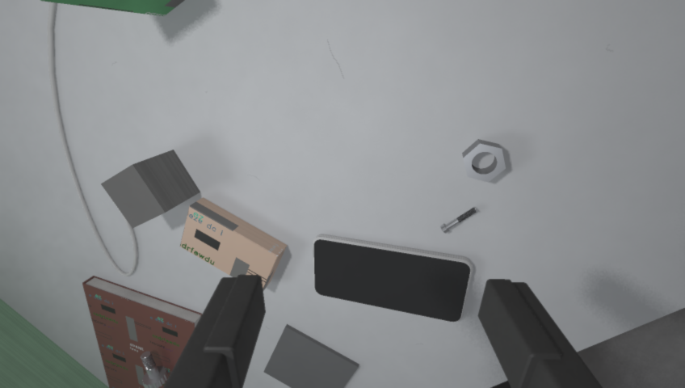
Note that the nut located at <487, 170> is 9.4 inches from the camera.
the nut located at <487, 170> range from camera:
9.4 inches.
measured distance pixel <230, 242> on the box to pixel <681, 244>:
14.1 inches.
